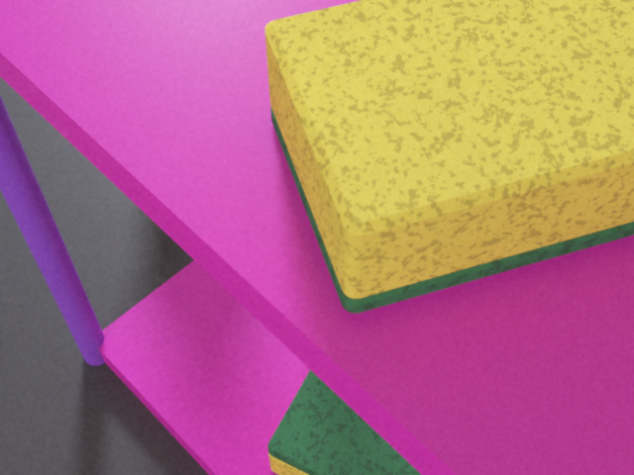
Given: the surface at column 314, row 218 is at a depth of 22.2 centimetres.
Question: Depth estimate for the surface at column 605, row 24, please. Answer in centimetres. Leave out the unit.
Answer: 21.9

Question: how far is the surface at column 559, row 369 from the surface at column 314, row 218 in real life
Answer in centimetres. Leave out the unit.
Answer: 6.7

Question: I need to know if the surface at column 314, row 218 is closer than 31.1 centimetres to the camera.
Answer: Yes

